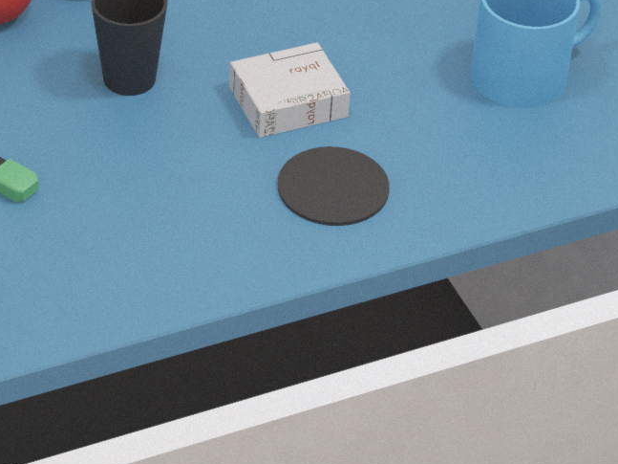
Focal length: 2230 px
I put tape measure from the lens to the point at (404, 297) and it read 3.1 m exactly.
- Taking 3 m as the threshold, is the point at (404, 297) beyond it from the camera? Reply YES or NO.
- YES.
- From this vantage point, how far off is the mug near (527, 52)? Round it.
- 2 m.
